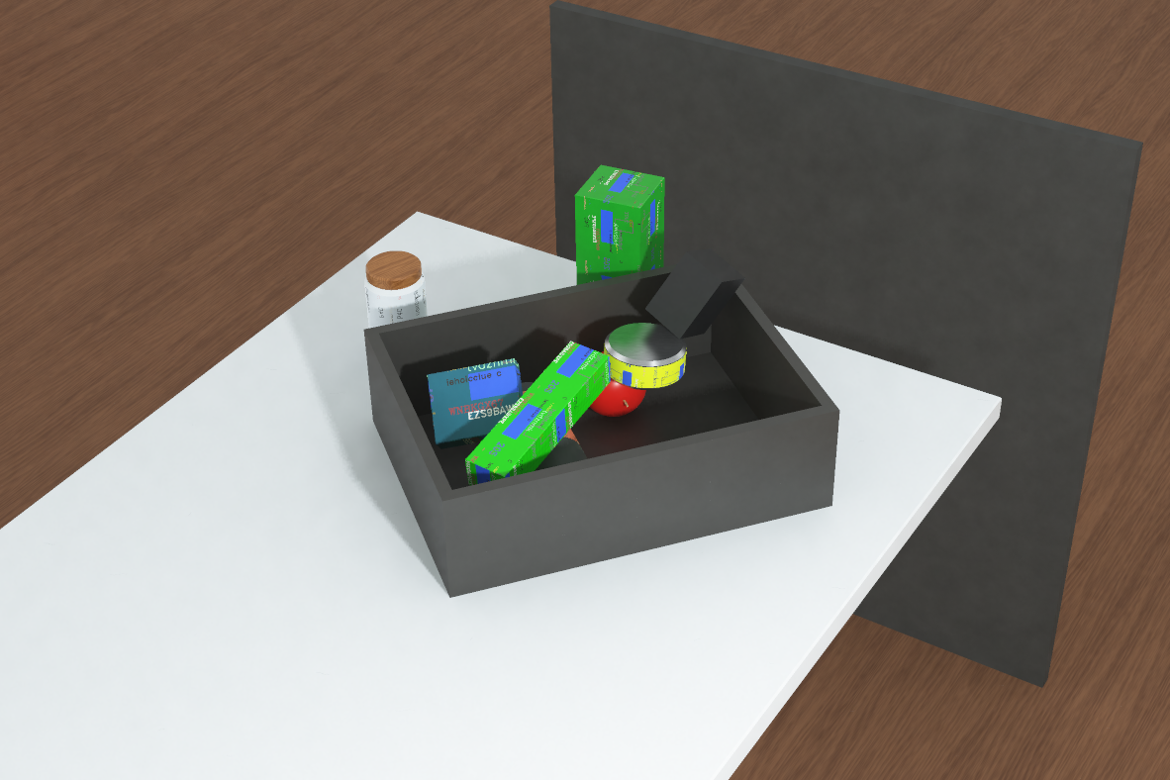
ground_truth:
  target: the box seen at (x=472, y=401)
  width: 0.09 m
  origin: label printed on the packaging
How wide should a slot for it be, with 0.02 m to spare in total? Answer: 0.11 m
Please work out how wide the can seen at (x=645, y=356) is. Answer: ~0.07 m
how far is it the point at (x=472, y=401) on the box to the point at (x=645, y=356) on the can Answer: ~0.18 m
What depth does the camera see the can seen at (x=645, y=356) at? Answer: ~1.86 m
